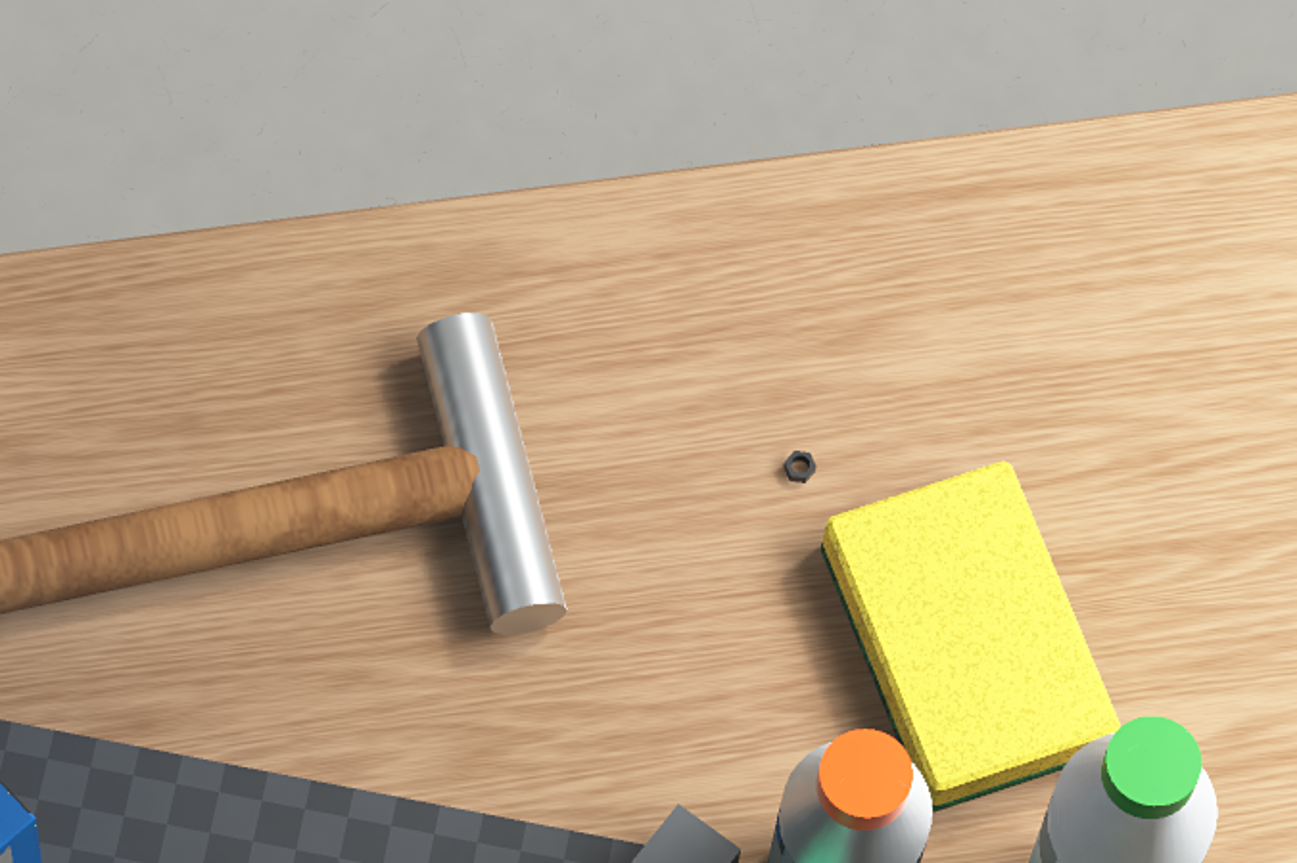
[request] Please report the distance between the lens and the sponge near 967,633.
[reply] 6.8 feet.
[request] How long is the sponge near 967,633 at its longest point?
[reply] 0.4 feet.
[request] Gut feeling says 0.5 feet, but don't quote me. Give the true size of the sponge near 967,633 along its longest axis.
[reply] 0.4 feet.
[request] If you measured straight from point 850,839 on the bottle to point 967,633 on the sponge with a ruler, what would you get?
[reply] 0.4 feet.
